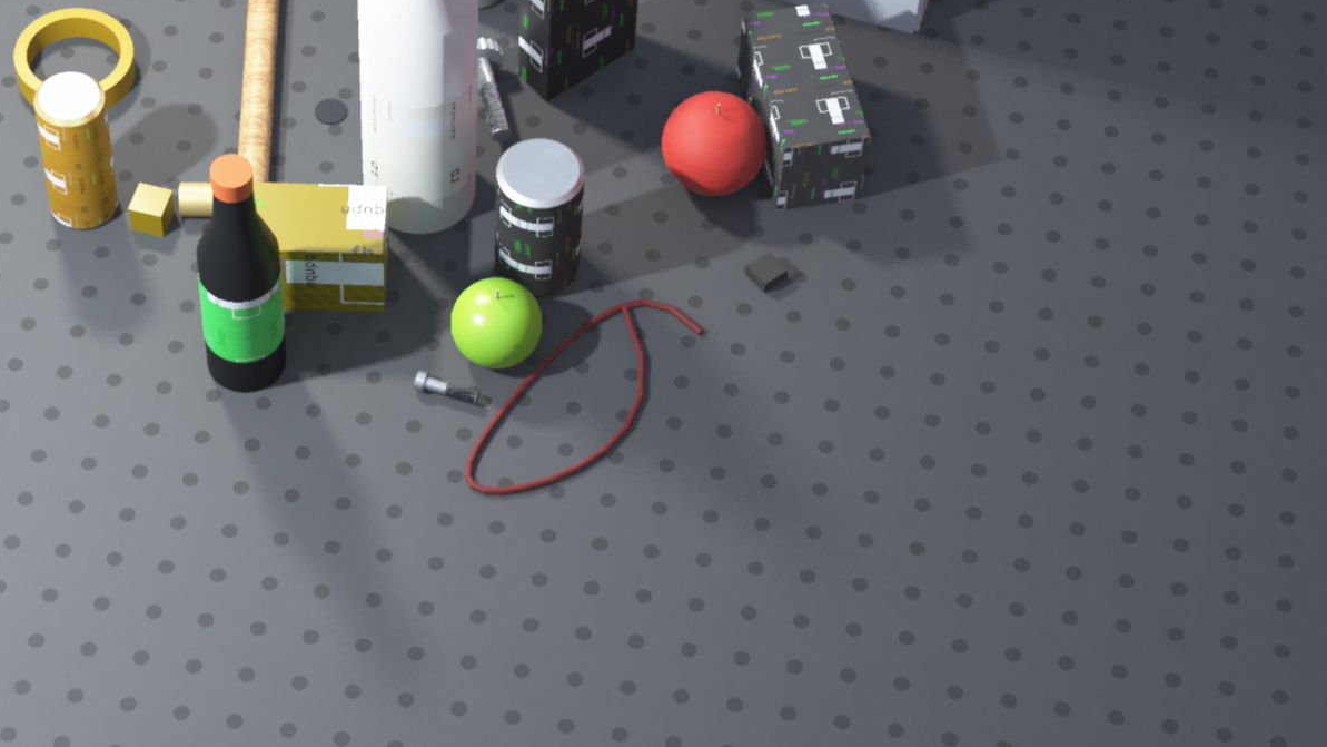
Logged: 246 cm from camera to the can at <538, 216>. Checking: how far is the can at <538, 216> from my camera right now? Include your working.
Depth = 246.0 cm (your figure)
Answer: 246.0 cm
